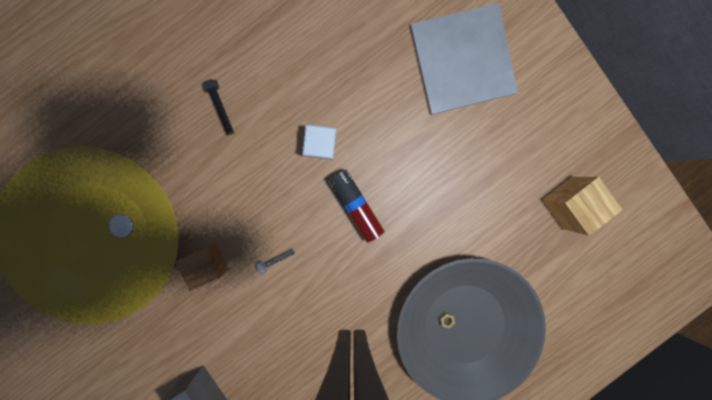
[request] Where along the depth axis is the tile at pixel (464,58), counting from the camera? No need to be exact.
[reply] About 14 inches.
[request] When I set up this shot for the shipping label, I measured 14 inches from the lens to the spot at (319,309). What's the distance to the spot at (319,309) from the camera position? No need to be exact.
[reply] 14 inches.
